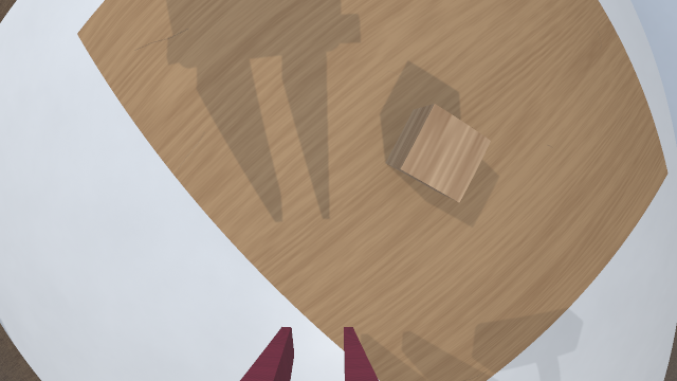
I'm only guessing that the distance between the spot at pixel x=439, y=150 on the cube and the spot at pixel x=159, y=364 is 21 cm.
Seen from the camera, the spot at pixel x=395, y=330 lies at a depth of 19 cm.
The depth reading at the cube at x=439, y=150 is 14 cm.
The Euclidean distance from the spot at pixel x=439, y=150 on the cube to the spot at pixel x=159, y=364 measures 25 cm.
